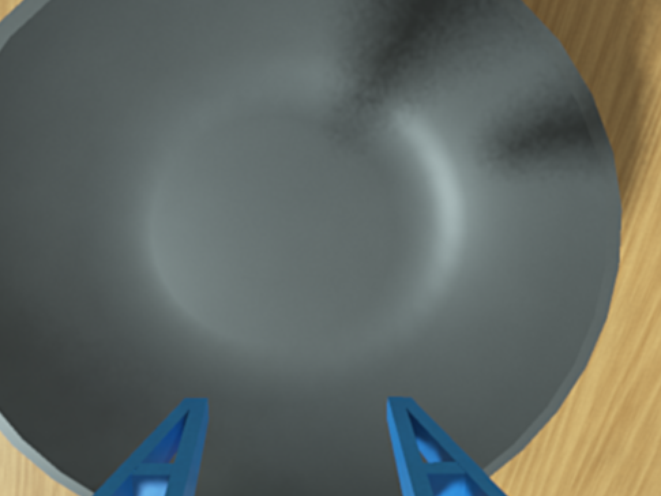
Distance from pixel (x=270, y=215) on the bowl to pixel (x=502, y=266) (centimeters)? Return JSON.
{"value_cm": 5.8}
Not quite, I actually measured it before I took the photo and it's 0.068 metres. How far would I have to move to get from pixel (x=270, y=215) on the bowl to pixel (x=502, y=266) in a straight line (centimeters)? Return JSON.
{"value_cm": 6.8}
